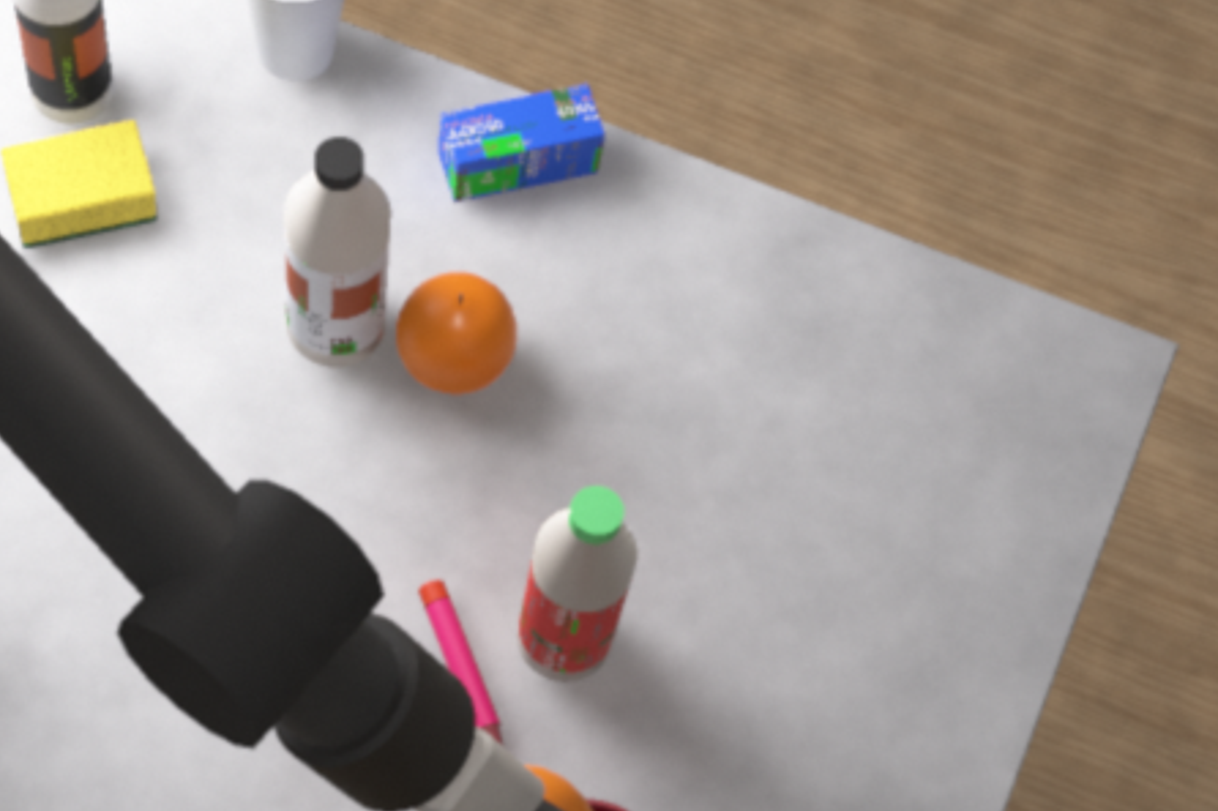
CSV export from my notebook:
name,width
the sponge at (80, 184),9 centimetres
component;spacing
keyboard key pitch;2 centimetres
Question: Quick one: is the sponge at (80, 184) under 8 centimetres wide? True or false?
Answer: False.

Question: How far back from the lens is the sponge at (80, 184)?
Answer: The depth is 151 centimetres.

